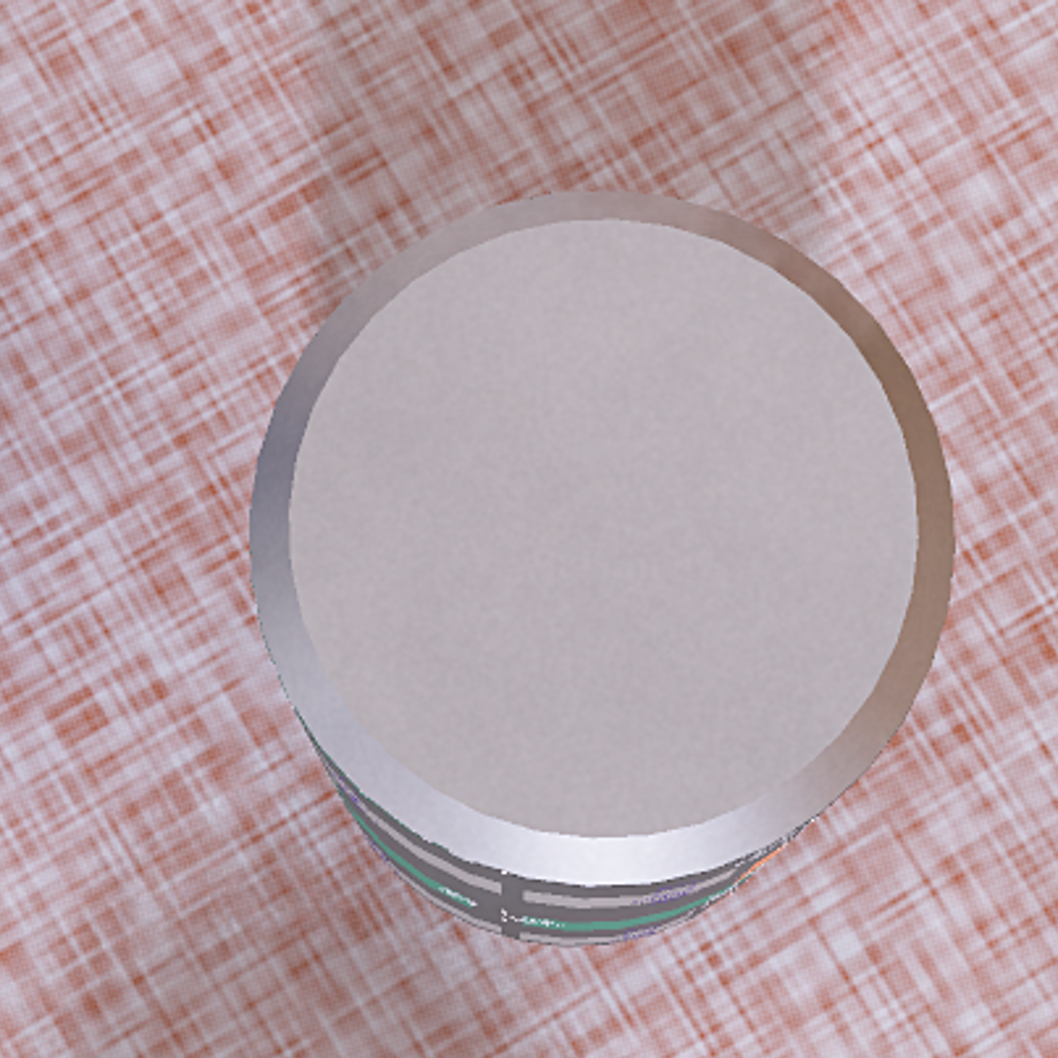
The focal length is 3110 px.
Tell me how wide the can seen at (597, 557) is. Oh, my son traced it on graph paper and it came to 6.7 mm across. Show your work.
6.7 mm can't be right, so I'll go by the picture.
Depth ~ 29.3 cm
Endpoints: (332, 778), (862, 307)
Size in the image = sqrt((862 - 332)**2 + (778 - 307)**2) = 709 px
Physical size = depth * size in the image / focal length = 29.3 * 709 / 3110 = 6.7 cm
